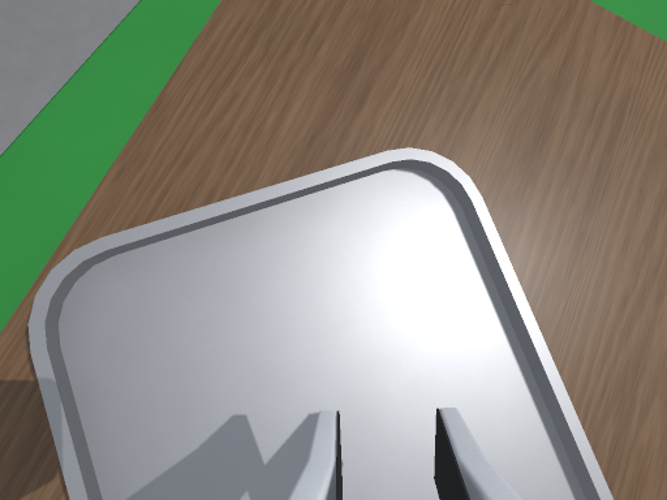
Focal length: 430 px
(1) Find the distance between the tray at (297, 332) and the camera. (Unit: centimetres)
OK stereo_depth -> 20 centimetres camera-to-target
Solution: The stated value is 20 centimetres.
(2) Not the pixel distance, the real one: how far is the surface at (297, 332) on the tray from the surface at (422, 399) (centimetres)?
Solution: Straight line: 6.7 centimetres.
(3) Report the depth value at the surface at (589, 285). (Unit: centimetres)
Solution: 23.1 centimetres.
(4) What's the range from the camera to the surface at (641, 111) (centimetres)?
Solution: The depth is 25.8 centimetres.
